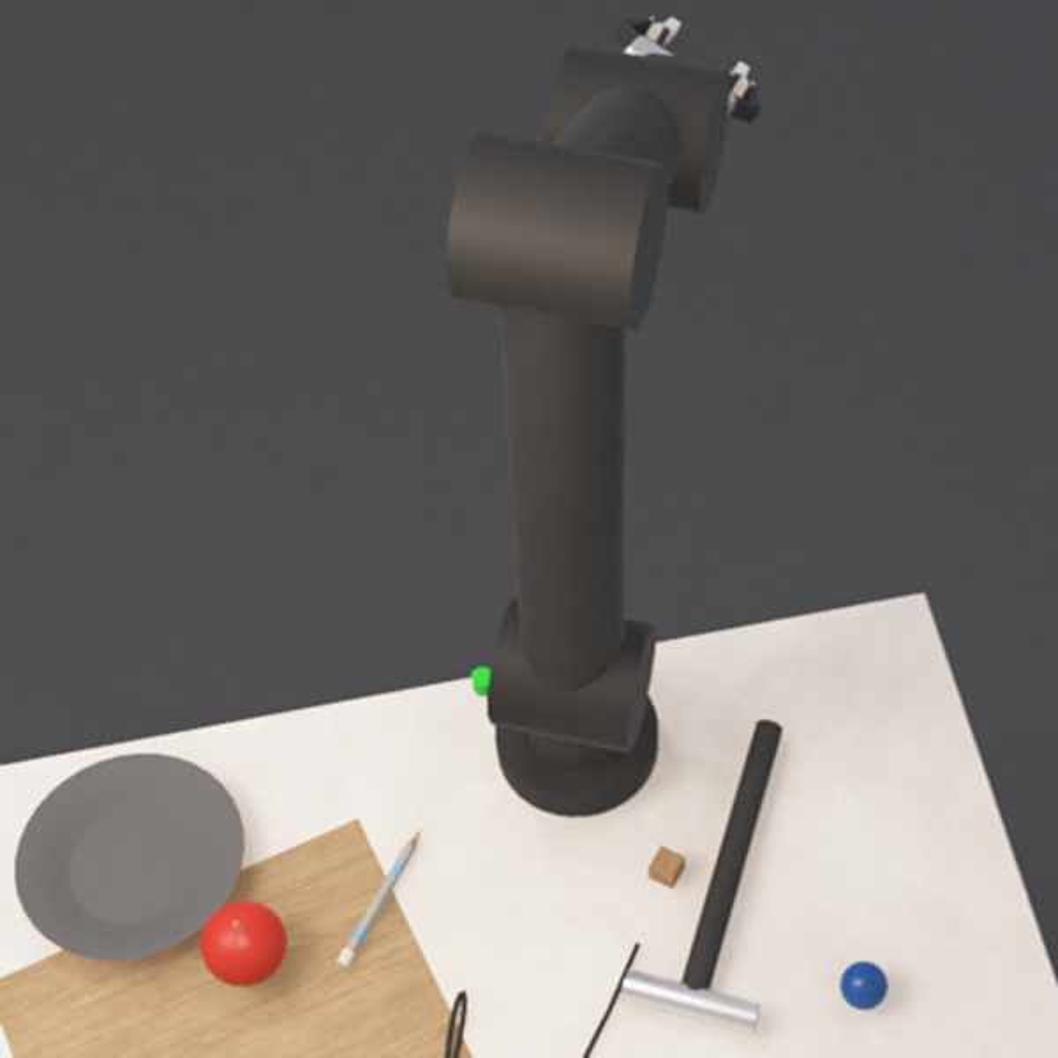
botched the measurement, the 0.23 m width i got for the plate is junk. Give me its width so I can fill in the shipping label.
0.19 m
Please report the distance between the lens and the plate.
1.78 m
